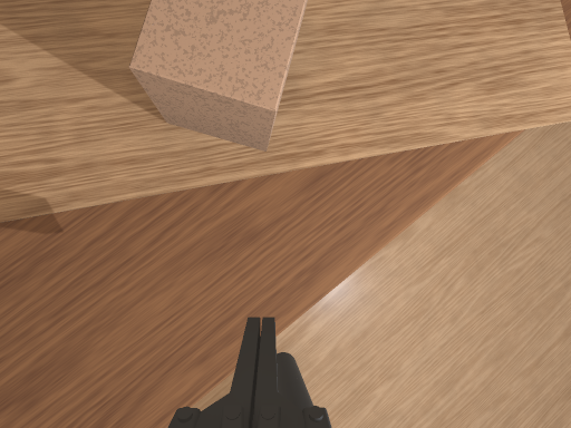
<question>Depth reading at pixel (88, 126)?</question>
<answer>Its depth is about 22.4 centimeters.</answer>
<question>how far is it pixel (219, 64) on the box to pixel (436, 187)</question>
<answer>About 18.7 centimeters apart.</answer>
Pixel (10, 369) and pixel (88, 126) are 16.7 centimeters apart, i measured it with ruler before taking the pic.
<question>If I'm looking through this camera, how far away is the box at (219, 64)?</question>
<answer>15.9 centimeters from the camera.</answer>
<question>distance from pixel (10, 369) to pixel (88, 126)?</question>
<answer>That's given as 16.7 centimeters.</answer>
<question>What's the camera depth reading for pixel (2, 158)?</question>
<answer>That's 21.5 centimeters.</answer>
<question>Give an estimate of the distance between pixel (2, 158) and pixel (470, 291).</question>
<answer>128.4 centimeters</answer>
